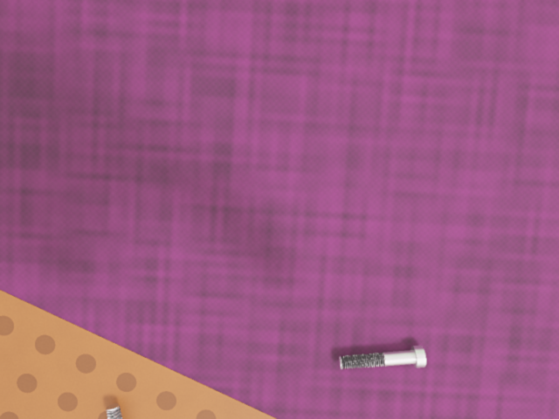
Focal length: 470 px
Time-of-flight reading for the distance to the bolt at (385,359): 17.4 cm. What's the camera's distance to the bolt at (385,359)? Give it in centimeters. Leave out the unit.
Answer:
17.4
